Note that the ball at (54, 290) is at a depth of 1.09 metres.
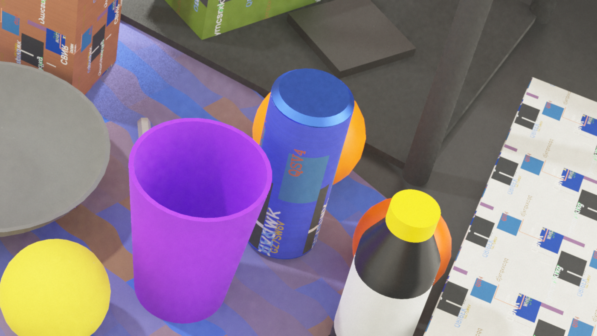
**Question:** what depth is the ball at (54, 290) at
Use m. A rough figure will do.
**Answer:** 1.09

